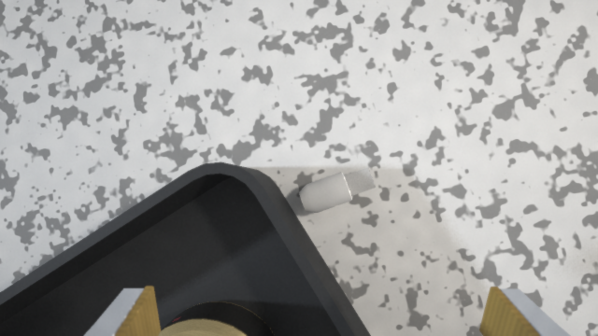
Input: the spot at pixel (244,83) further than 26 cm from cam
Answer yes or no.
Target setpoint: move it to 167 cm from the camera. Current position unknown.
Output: no
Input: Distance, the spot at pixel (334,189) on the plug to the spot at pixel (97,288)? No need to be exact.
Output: About 17 cm apart.
